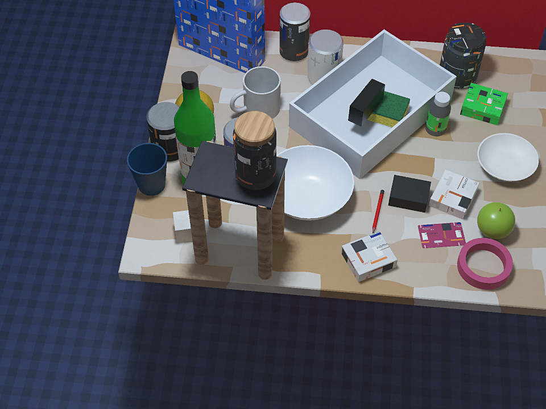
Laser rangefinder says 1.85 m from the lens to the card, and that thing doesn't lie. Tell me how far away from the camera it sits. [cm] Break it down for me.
Depth ≈ 185.0 cm, as given
There's nothing to calculate: the depth is 185.0 cm.
